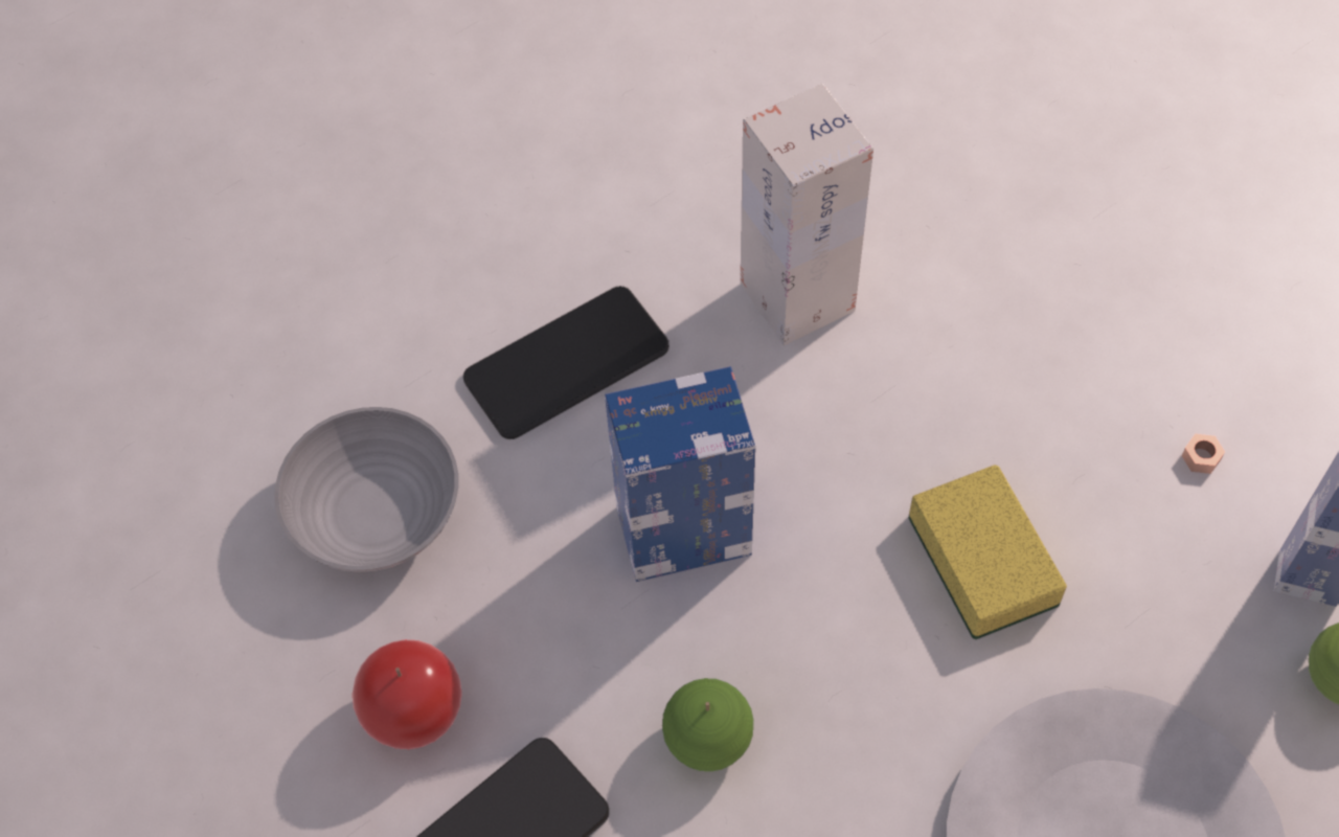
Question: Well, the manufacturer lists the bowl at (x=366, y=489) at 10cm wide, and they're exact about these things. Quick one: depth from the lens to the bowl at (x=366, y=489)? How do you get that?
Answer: True size = 10.0 cm (your figure)
Edge pixels: (275, 489), (457, 489)
Size in the image = 457 - 275 = 182 px
Focal length ≈ 1850 px
Depth = focal length × true size / size in the image = 1850 × 10.0 / 182 = 101.6 cm
